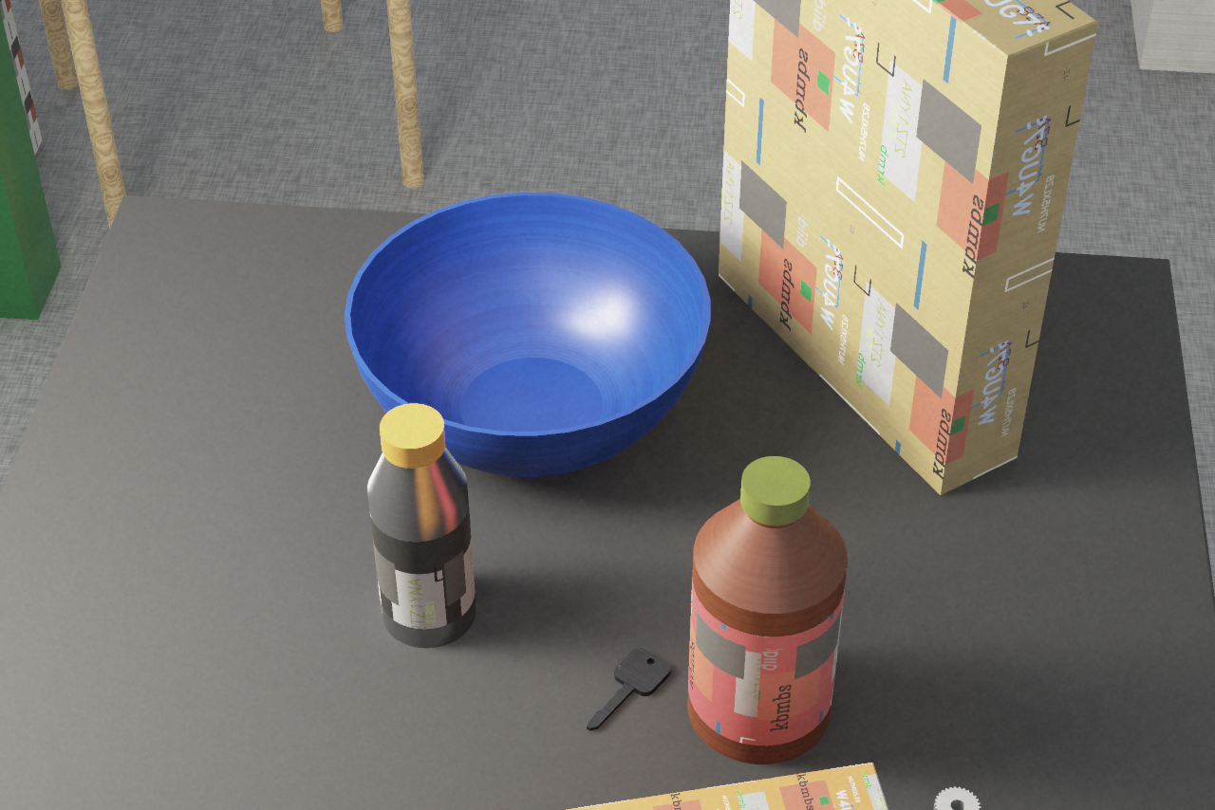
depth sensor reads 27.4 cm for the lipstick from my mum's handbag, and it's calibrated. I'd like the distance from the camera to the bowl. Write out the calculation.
Actual size ≈ 19.2 cm
Endpoints: (346, 334), (706, 334)
Apparent size = 706 - 346 = 360 px
Focal length ≈ 2150 px
Depth = focal length × actual size / apparent size = 2150 × 19.2 / 360 = 114.7 cm
